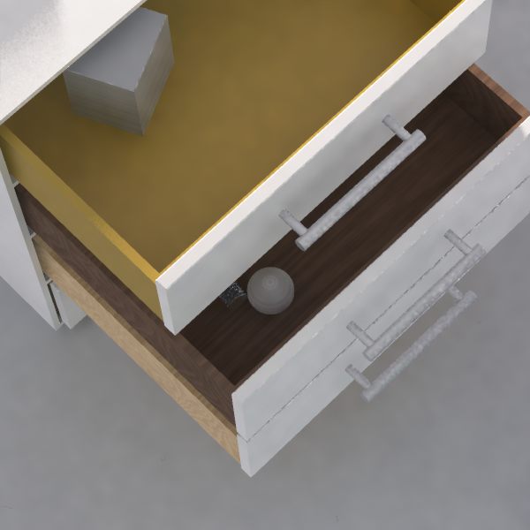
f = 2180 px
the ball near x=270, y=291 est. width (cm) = 4
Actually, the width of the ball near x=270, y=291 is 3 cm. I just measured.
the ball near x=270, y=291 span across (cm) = 3
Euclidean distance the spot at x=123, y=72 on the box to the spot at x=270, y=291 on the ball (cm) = 18
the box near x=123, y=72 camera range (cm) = 134
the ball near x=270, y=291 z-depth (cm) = 142
